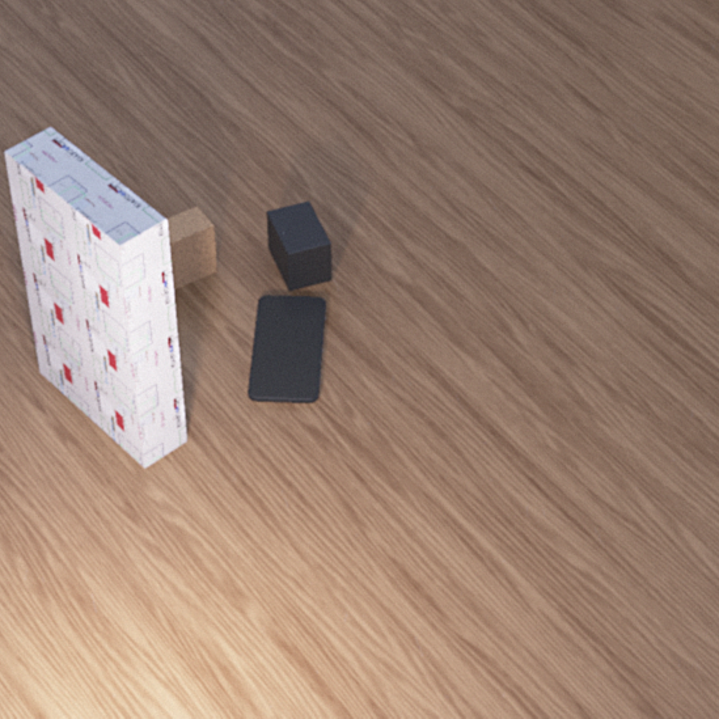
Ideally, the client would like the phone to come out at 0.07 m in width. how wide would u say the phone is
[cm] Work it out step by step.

Distance: about 222.8 cm
Opposite edges: (254, 346), (321, 351)
Size in pixels = sqrt((321 - 254)^2 + (351 - 346)^2) = 67 px
Focal length: about 2030 px
True size = distance * size in pixels / focal length = 222.8 * 67 / 2030 = 7.4 cm
